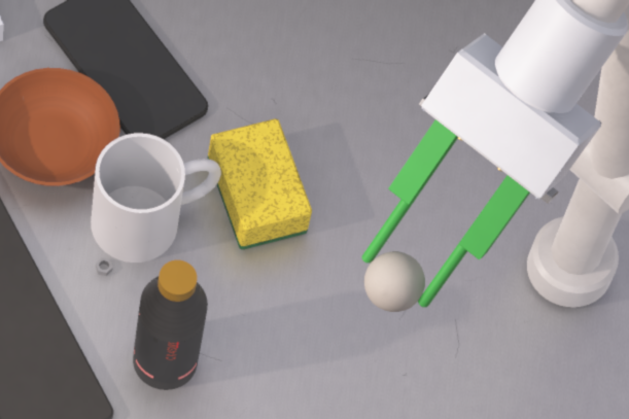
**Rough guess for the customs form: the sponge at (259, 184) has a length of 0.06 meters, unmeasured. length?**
About 0.1 meters

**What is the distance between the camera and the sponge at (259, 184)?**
About 2.47 meters

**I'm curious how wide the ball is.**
About 0.04 meters

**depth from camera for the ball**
About 2.06 meters

